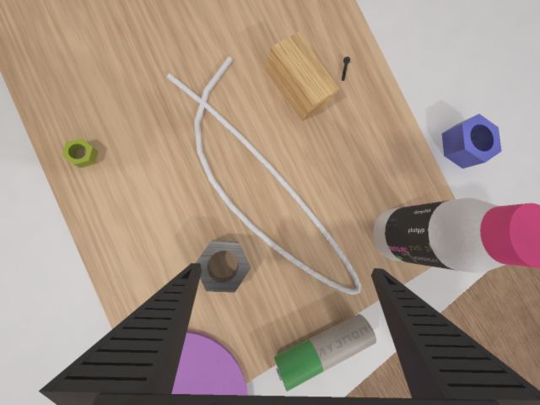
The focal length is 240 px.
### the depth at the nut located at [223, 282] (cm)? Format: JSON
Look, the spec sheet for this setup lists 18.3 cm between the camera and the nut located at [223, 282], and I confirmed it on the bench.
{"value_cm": 18.3}

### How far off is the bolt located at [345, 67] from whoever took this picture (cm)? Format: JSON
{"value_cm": 24.3}

